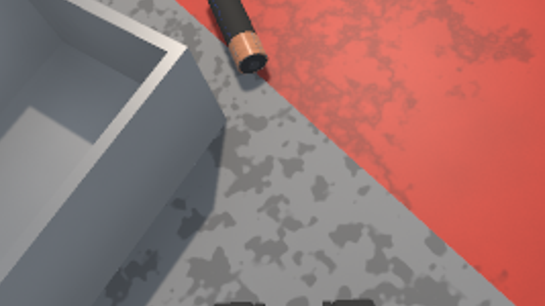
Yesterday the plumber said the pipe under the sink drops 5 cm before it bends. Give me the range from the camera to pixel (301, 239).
26 cm
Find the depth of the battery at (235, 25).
29.1 cm
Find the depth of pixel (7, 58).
29.7 cm
